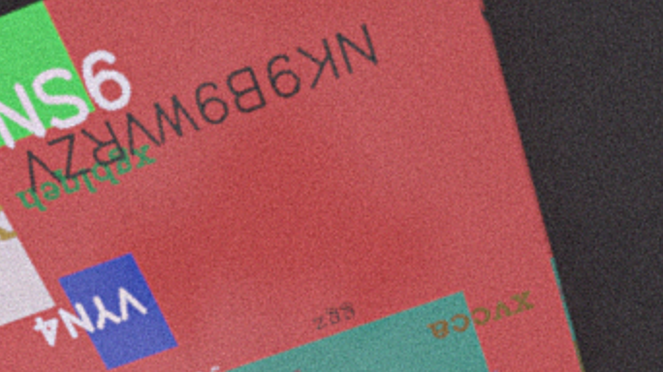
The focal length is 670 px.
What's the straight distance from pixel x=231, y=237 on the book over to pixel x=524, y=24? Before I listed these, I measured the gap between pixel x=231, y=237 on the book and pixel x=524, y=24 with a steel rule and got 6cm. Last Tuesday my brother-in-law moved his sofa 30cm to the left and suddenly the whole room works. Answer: 6cm
